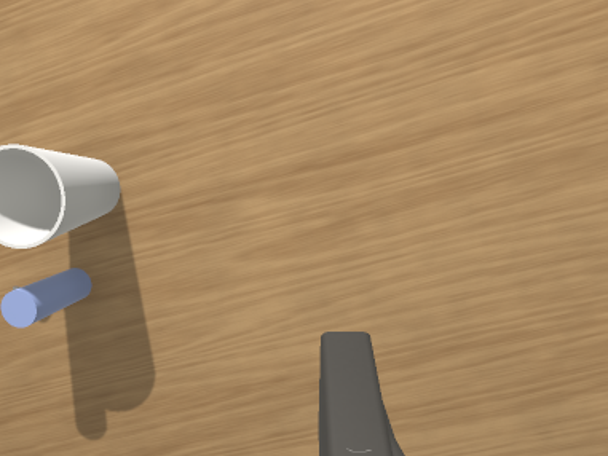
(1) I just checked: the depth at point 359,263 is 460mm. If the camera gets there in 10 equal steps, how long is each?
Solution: That comes to 46mm.
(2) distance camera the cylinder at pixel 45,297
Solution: Depth: 432mm.
